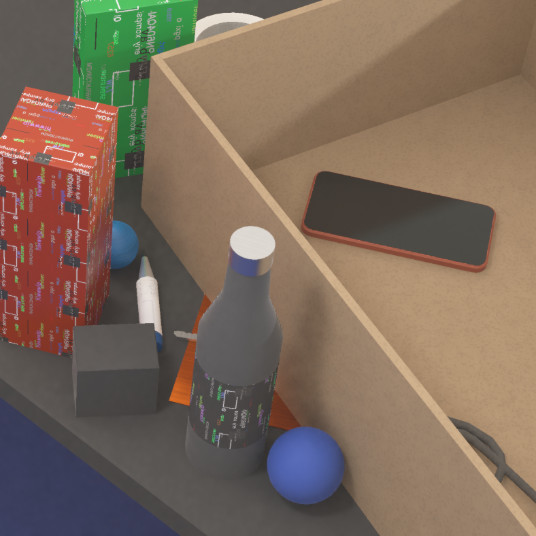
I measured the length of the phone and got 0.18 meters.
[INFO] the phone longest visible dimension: 0.18 meters
